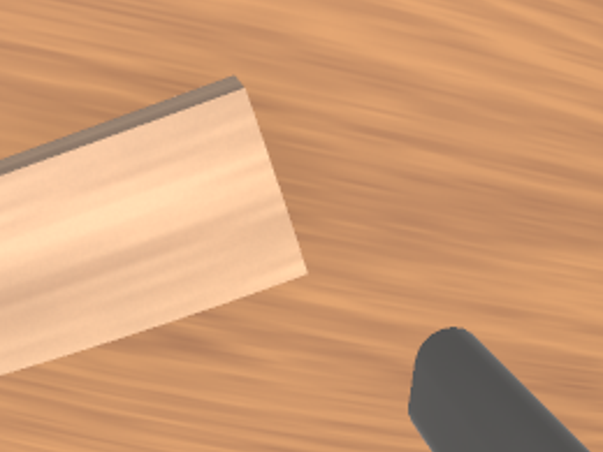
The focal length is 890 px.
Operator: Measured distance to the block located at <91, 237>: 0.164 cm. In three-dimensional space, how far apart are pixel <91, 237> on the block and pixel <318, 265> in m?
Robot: around 0.053 m
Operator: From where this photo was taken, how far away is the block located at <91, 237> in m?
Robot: That 0.164 cm doesn't fit this picture. I'd estimate 0.164 m.
